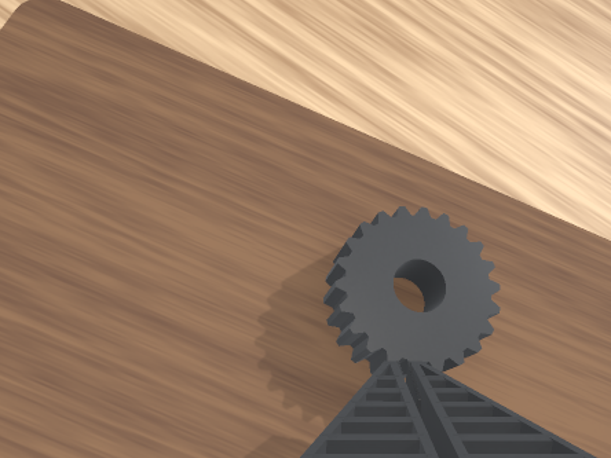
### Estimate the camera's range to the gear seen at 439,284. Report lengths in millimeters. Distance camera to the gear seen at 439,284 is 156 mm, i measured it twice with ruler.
156 mm

